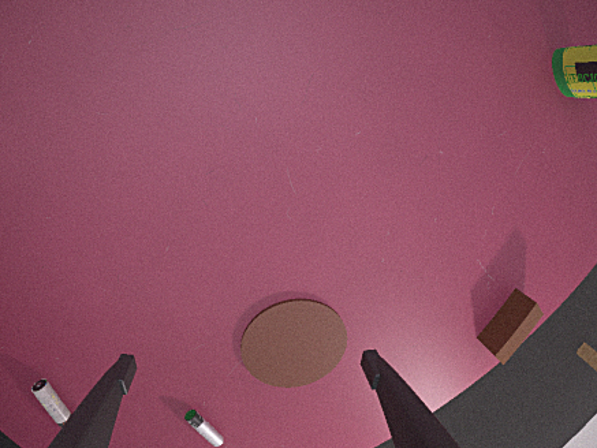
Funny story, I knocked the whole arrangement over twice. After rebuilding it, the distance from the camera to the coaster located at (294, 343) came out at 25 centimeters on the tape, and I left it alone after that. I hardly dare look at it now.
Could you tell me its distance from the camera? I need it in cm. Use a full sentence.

The distance between the lens and the coaster located at (294, 343) is 25 centimeters.

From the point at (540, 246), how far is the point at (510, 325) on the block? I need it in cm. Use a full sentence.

Going straight from the point at (510, 325) on the block to the point at (540, 246) covers 9.3 centimeters.

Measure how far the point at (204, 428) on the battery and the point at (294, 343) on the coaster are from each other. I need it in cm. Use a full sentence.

In the real scene, the point at (204, 428) on the battery and the point at (294, 343) on the coaster are separated by 12.6 centimeters, point to point.

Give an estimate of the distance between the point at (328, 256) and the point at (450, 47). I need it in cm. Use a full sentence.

A string stretched from the point at (328, 256) to the point at (450, 47) would measure 19.8 centimeters.

